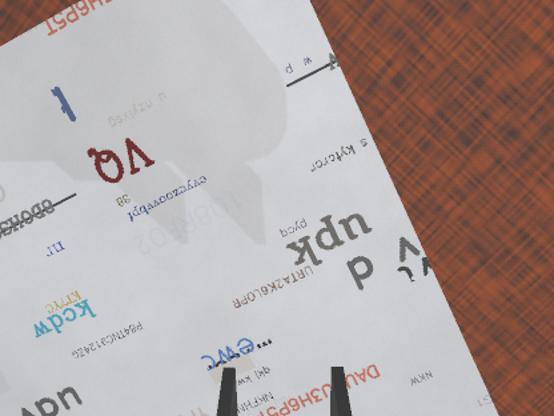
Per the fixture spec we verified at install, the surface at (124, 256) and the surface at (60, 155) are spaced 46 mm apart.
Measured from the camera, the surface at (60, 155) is 208 mm away.
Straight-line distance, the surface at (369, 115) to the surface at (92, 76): 103 mm.
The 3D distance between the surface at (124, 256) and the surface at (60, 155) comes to 46 mm.
